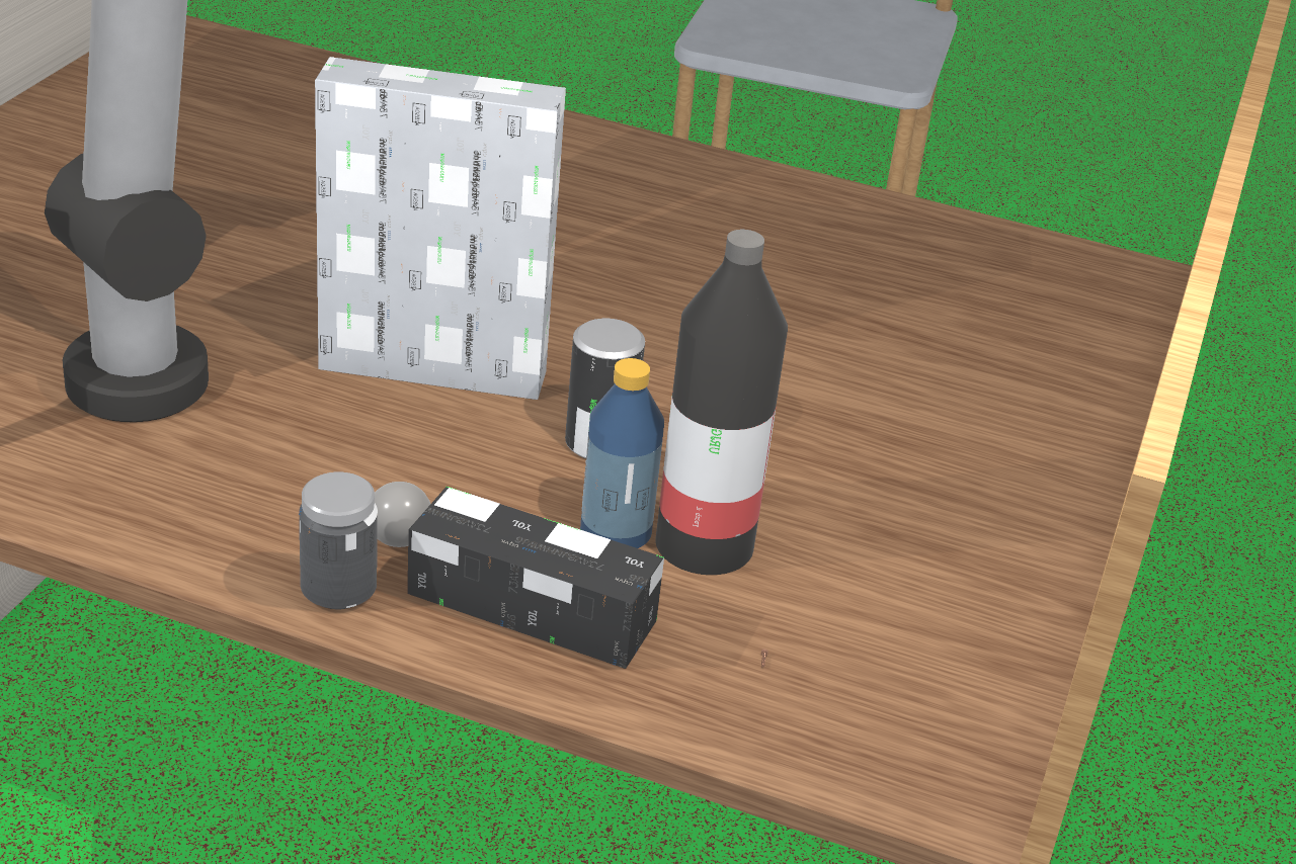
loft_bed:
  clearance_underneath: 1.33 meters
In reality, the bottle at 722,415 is 0.09 meters wide.
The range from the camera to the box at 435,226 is 1.76 meters.
